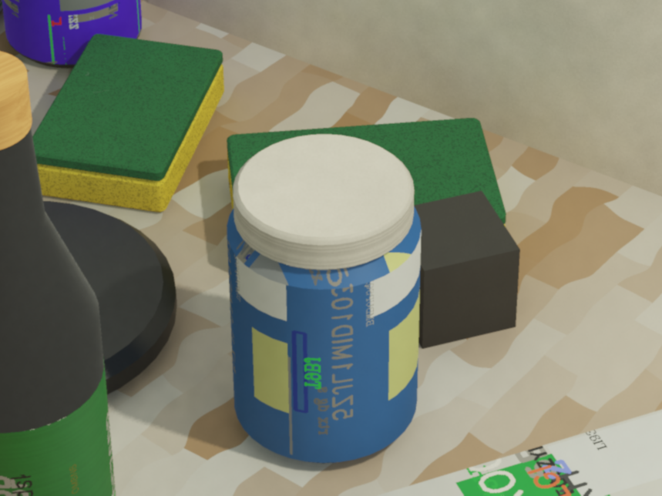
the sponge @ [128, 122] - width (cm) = 7
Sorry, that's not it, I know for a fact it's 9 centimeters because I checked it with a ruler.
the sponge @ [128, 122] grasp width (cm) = 9
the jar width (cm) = 9
